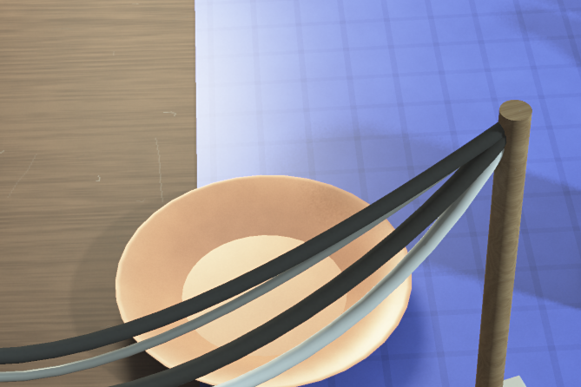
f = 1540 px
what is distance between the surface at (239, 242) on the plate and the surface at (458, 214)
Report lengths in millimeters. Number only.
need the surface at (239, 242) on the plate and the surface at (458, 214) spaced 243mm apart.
303
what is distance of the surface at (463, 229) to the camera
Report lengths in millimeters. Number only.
896
